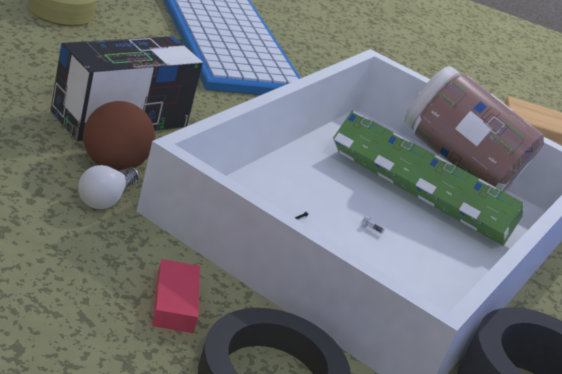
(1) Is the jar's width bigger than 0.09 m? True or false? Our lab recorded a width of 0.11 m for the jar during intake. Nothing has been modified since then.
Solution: true
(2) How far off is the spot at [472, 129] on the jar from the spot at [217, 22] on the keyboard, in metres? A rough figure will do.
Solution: It comes to 0.56 m.
